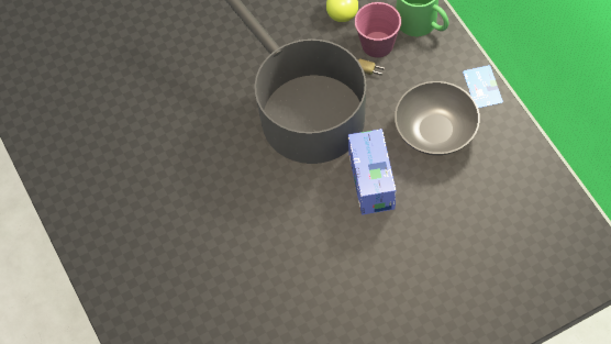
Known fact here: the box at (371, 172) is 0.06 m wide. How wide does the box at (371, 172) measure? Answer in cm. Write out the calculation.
Physical size = 6.0 cm (your figure)
There's nothing to calculate: the width is 6.0 cm.
